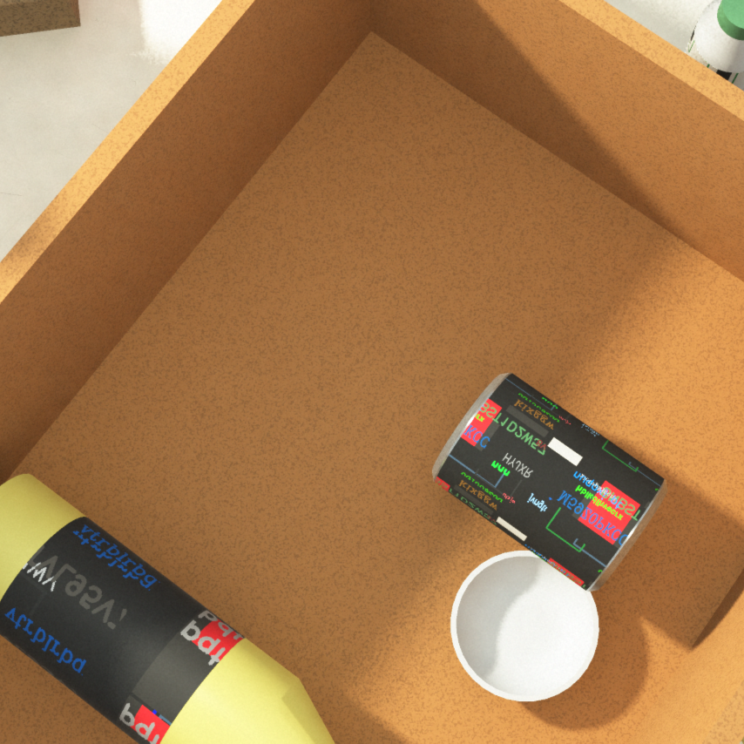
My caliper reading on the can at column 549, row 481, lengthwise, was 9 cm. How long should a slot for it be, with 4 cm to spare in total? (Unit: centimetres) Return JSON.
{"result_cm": 13}

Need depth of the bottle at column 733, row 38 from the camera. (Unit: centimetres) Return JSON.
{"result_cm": 62}

